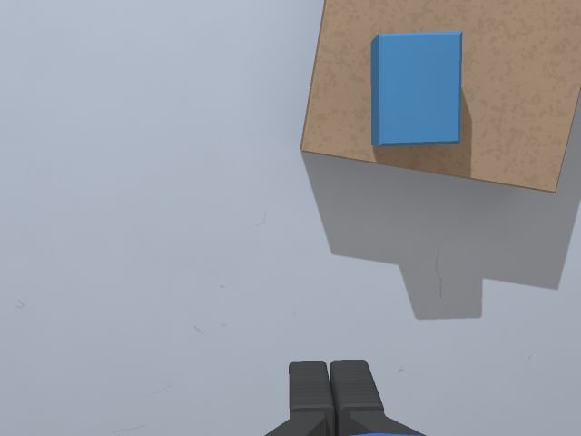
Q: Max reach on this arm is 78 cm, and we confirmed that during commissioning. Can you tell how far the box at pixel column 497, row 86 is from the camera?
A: 24.4 cm
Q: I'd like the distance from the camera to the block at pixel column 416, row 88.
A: 22.1 cm
